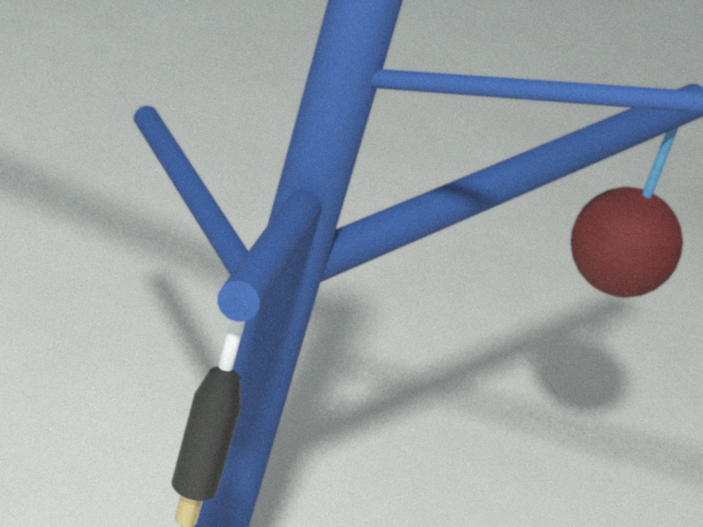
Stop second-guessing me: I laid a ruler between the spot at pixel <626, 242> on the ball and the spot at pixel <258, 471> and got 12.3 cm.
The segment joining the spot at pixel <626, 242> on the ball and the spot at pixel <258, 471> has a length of 12.3 cm.
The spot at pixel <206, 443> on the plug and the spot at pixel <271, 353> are 6.3 cm apart.
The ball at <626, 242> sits 41.8 cm from the camera.
